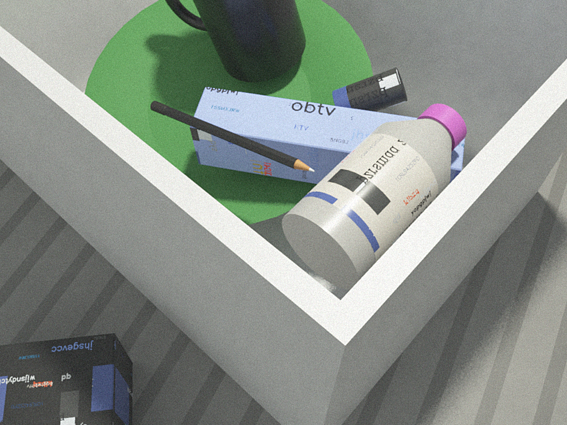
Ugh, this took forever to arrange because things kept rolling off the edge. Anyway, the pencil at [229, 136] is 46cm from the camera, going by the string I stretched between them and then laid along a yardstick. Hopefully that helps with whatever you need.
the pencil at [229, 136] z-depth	46cm
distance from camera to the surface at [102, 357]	45.3cm
